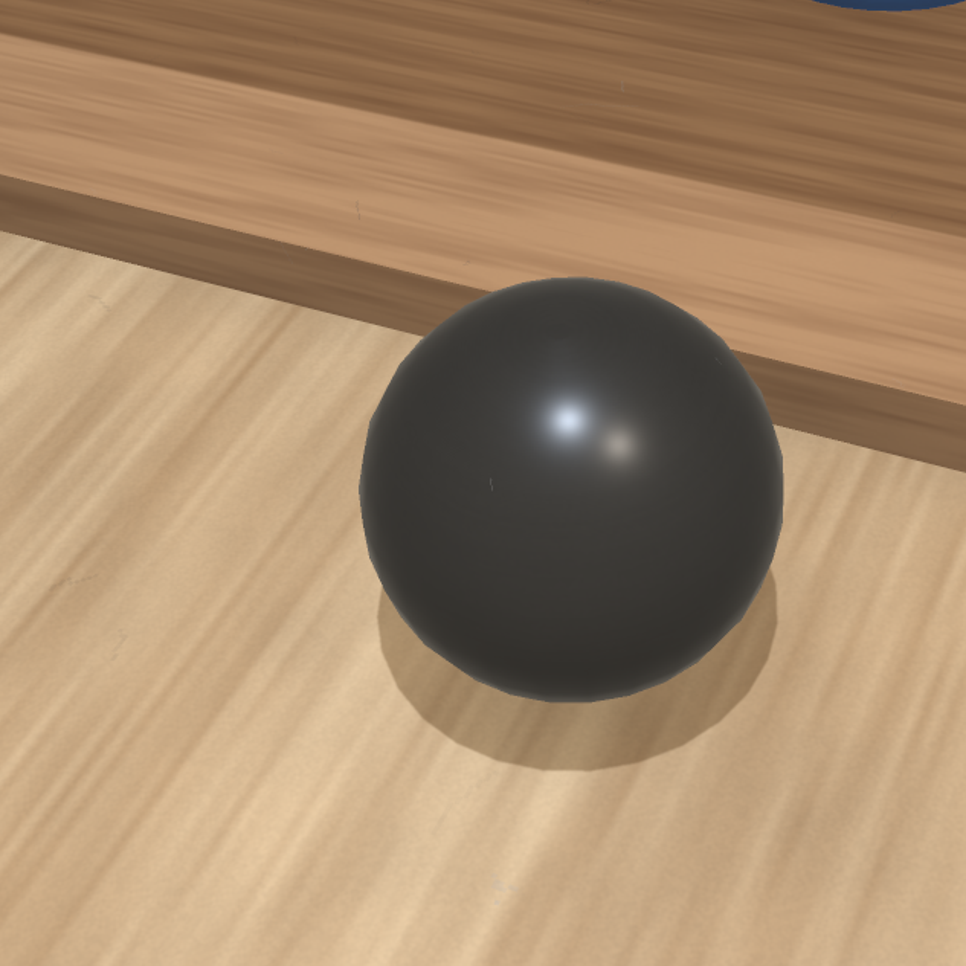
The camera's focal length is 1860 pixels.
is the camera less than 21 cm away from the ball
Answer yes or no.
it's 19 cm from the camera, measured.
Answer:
Yes
